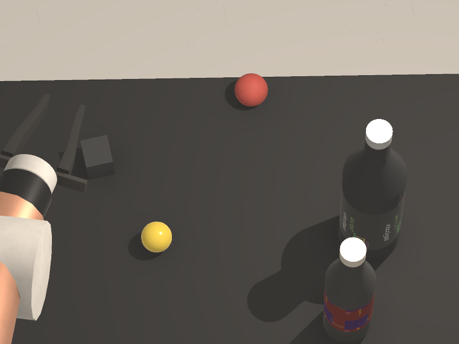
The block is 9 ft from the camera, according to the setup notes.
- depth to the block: 9 ft
